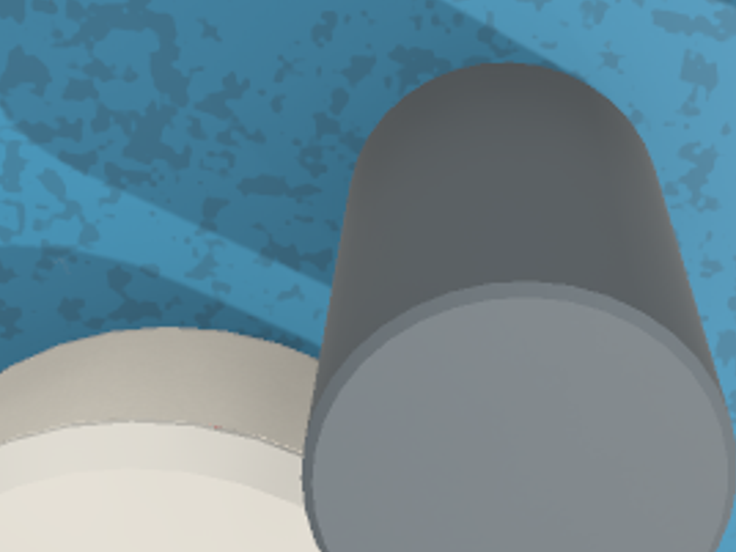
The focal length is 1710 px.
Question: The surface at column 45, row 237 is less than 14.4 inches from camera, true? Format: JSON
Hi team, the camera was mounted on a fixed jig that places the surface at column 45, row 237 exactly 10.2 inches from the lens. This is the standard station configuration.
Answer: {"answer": true}

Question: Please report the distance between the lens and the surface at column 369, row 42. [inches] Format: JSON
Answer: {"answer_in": 9.6}

